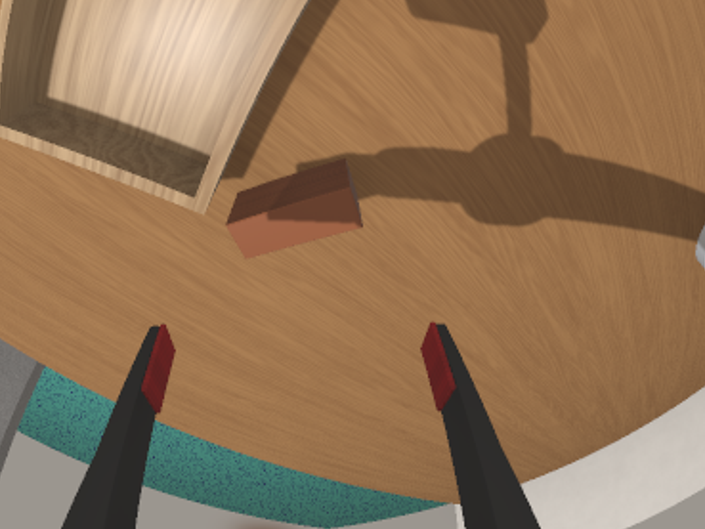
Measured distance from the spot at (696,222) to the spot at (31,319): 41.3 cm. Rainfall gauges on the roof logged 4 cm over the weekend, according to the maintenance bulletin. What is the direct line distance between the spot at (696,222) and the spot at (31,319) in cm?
41.3 cm
